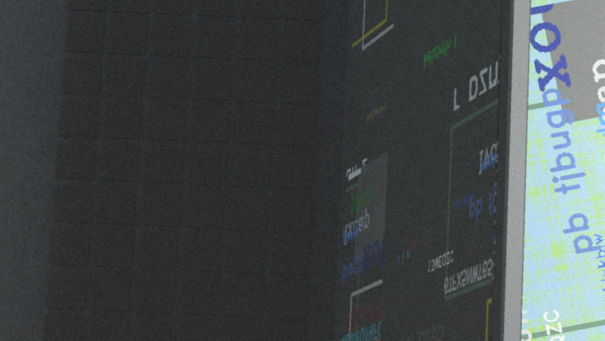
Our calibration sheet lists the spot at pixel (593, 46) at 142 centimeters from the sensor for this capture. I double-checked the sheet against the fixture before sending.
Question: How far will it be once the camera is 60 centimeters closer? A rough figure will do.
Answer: 82 centimeters.

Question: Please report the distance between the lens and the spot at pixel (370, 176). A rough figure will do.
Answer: 133 centimeters.

